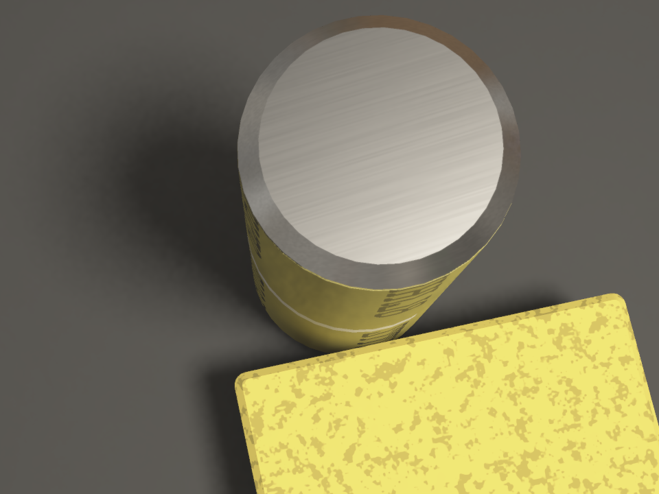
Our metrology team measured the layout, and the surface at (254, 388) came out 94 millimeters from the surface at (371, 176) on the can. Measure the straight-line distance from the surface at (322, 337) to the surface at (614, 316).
68 millimeters
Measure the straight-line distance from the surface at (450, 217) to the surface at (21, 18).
173 millimeters
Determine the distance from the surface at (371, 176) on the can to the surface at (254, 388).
94 millimeters
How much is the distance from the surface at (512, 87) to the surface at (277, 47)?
64 millimeters
